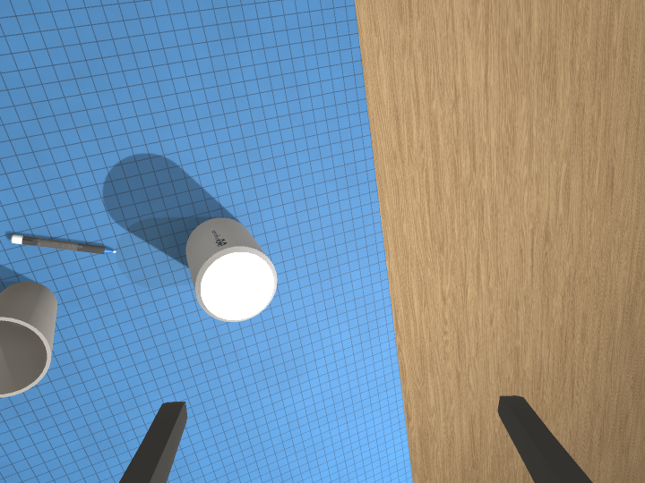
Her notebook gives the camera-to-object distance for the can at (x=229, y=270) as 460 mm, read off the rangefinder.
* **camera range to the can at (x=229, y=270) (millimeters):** 460
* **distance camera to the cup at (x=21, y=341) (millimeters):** 501
